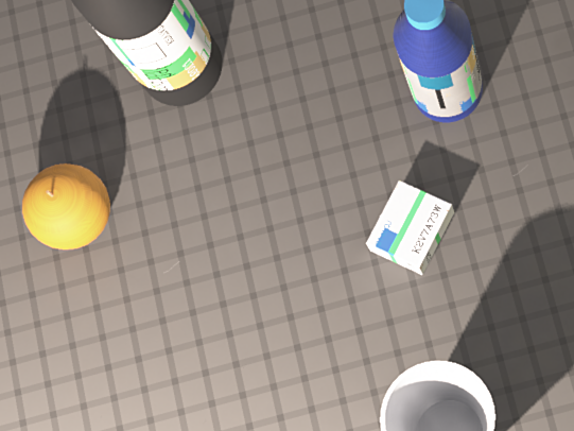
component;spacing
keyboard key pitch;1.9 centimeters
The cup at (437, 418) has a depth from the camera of 117 centimeters.
